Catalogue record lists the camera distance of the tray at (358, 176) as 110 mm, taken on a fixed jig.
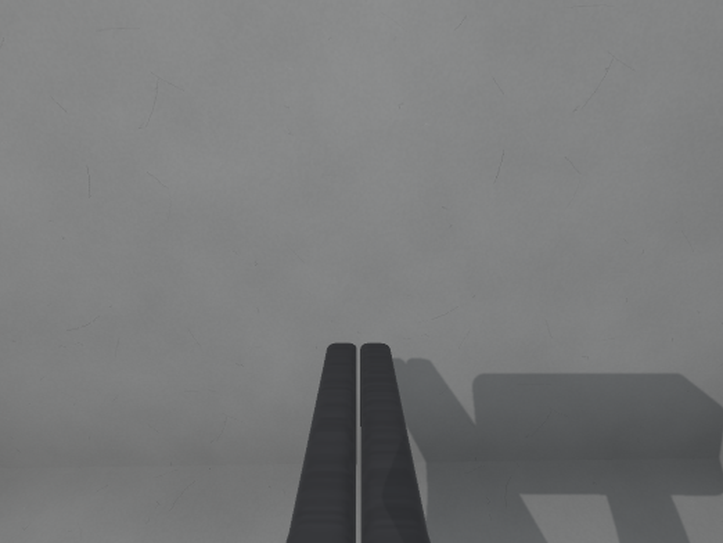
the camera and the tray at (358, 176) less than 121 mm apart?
yes

